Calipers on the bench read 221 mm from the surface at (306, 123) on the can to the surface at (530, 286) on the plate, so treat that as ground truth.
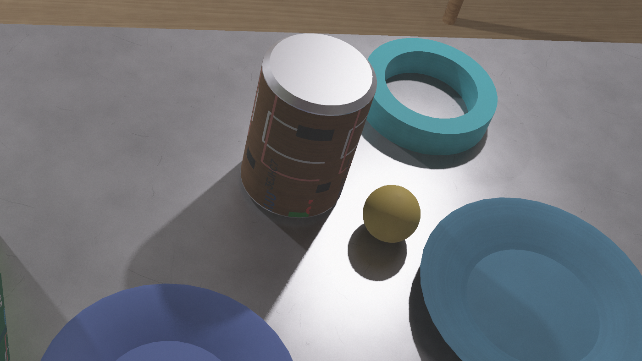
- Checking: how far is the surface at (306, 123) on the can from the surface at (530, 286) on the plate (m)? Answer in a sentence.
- Measured in 3D, the distance from the surface at (306, 123) on the can to the surface at (530, 286) on the plate is 0.221 metres.
